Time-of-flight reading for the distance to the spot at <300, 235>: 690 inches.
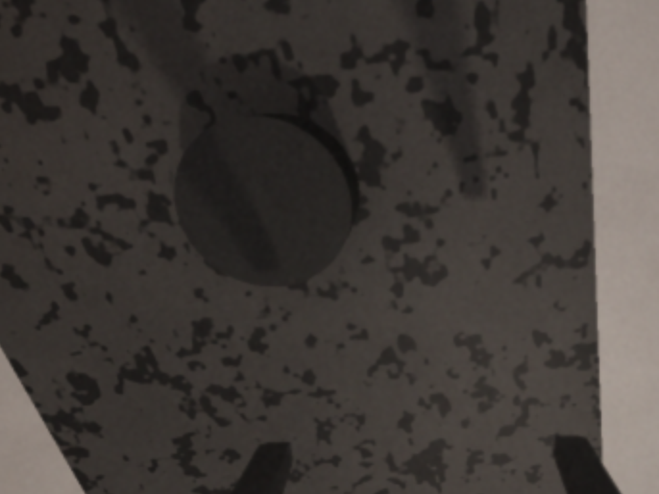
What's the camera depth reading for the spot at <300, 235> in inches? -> That 690 inches doesn't fit this picture. I'd estimate 5.1 inches.
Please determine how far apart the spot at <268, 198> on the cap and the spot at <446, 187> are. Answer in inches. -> 2.2 inches
